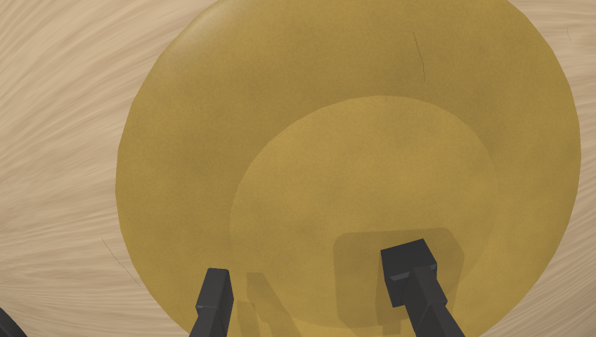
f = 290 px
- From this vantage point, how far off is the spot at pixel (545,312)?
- 0.149 metres
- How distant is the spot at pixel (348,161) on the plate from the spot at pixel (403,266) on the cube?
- 0.045 metres
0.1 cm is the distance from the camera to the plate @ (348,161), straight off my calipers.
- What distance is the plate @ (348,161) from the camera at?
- That 0.1 cm doesn't fit this picture. I'd estimate 0.1 metres.
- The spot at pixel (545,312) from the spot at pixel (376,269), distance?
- 0.178 metres
